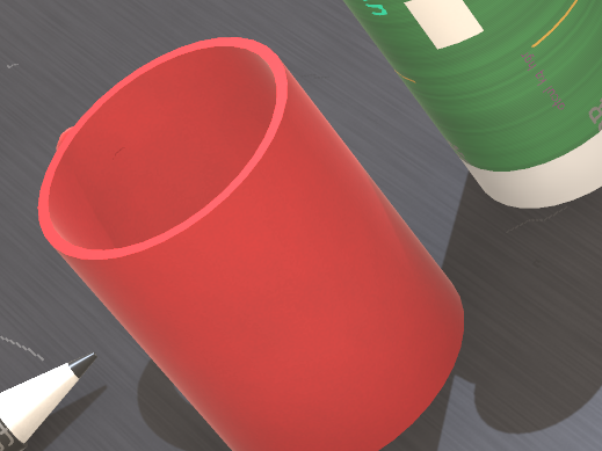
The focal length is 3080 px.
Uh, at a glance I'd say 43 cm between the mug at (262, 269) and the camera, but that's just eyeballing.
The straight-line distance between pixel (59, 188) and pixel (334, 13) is 17 cm.
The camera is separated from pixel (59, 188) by 77.1 cm.
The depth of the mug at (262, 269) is 73.7 cm.
